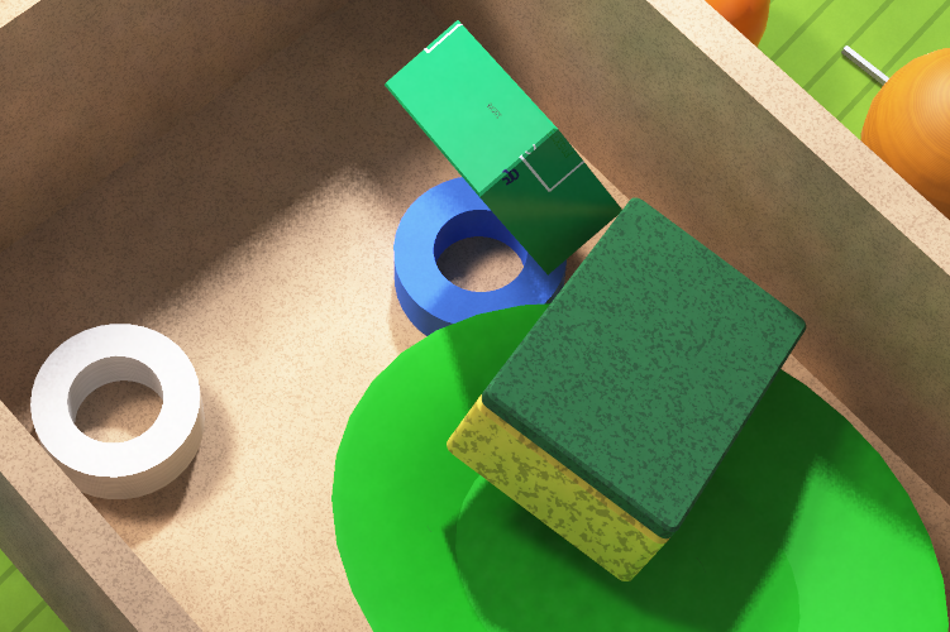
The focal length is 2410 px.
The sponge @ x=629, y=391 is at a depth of 703 mm.
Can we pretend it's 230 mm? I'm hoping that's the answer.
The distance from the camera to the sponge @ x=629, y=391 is 703 mm.
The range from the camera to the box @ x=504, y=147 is 725 mm.
